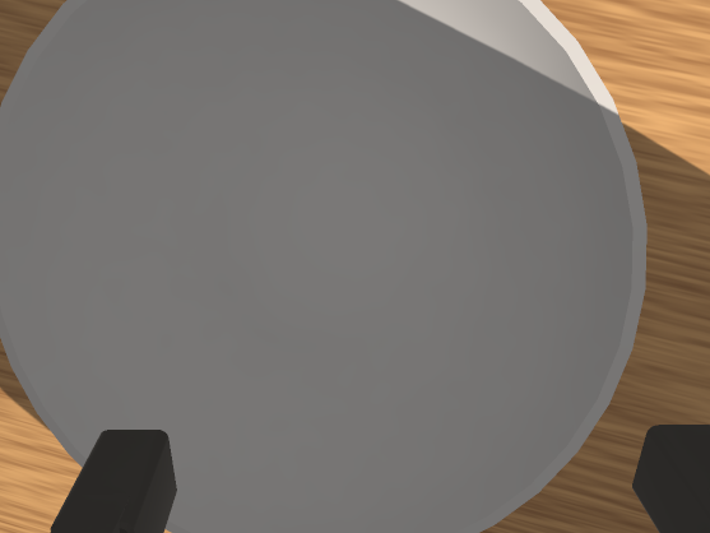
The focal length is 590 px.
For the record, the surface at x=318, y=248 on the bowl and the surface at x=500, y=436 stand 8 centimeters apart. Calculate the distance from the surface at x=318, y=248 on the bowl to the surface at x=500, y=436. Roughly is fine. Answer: 8 centimeters
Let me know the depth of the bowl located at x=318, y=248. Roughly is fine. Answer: 19 centimeters
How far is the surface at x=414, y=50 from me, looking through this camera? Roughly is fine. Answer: 16 centimeters
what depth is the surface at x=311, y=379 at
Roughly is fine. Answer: 20 centimeters
